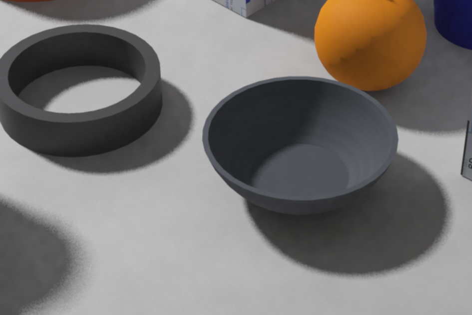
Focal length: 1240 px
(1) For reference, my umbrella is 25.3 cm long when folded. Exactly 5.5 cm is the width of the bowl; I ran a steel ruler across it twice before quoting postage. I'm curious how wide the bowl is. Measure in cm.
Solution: 5.5 cm
